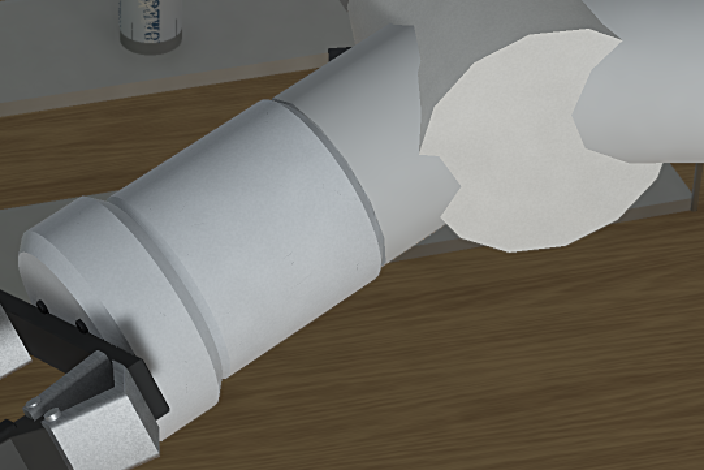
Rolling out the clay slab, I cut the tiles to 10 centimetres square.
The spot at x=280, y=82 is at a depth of 331 centimetres.
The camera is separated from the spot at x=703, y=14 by 79 centimetres.
